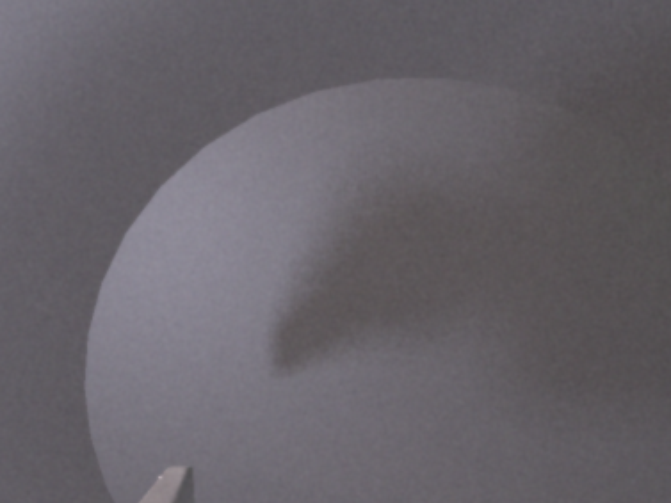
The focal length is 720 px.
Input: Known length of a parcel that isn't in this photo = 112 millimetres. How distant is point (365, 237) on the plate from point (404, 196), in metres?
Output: 0.009 m
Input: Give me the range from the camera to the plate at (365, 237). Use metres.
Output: 0.119 m
